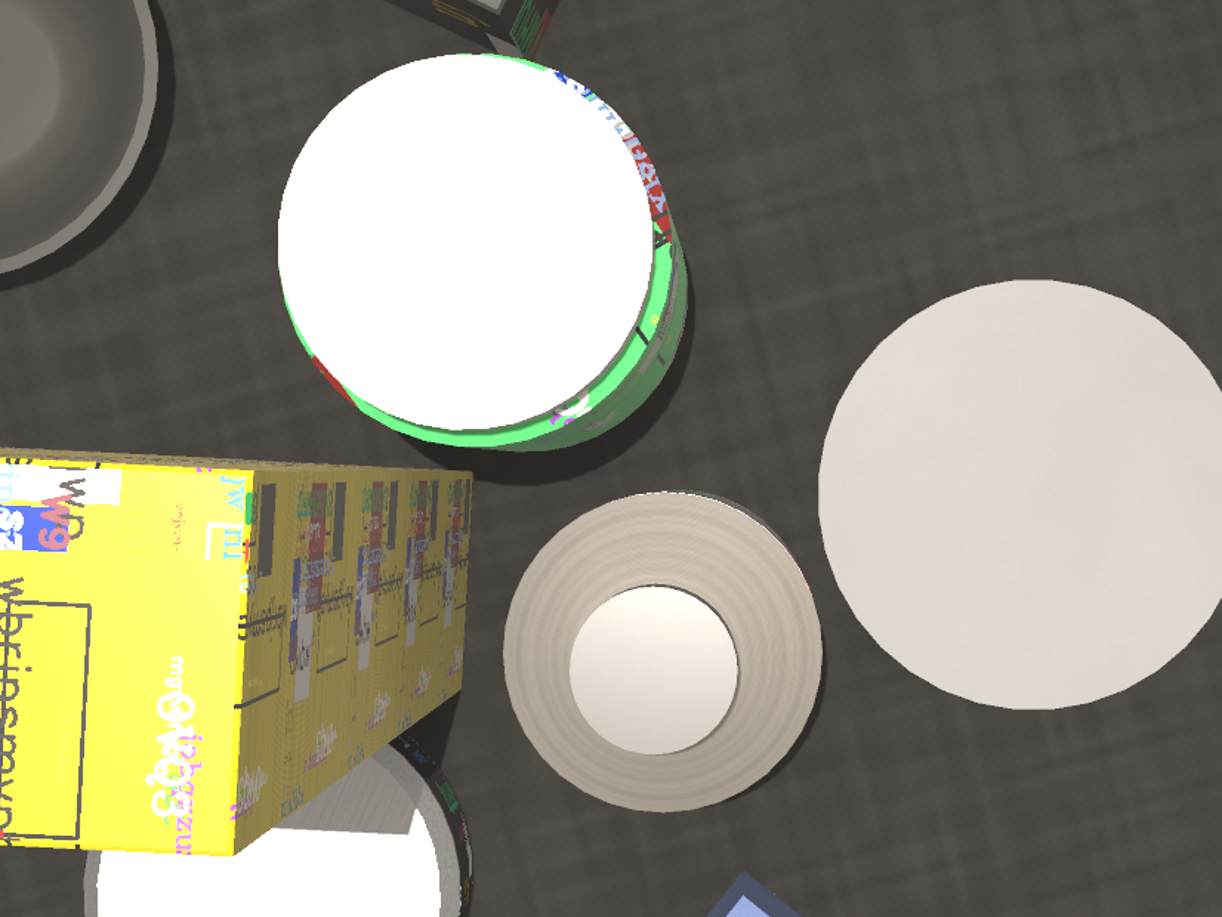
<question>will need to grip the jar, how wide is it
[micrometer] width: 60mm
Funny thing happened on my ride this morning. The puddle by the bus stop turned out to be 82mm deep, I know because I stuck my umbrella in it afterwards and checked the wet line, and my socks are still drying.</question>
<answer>60mm.</answer>
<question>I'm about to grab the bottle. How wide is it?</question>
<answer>About 46mm.</answer>
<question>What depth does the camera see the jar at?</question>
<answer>About 367mm.</answer>
